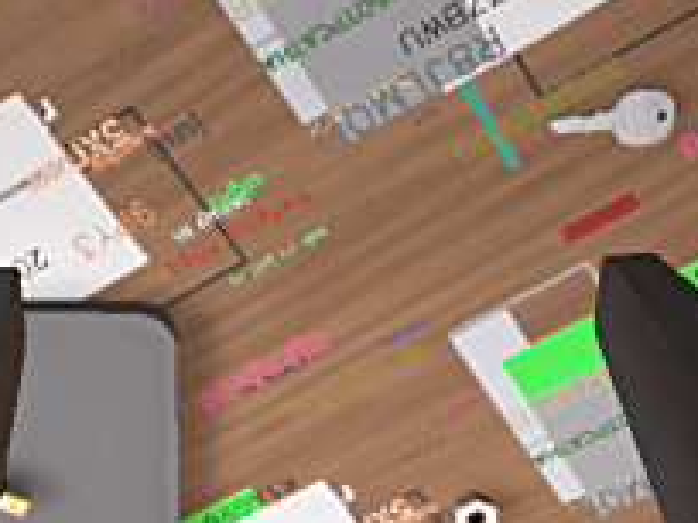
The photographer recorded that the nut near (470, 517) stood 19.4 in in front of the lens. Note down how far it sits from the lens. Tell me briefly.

The camera is separated from the nut near (470, 517) by 19.4 in.

